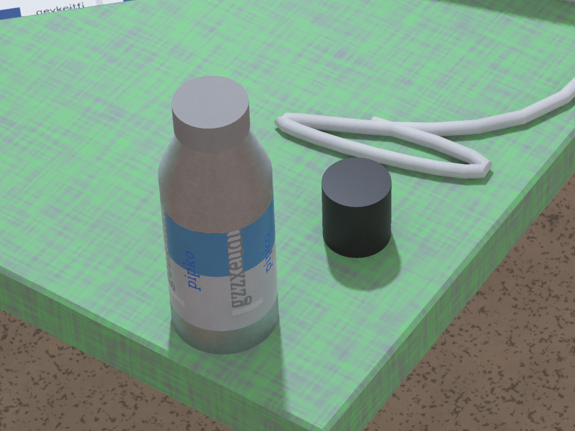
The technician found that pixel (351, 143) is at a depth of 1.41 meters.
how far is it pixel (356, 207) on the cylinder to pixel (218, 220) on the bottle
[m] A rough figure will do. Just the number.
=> 0.13
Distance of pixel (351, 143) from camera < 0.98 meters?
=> No.
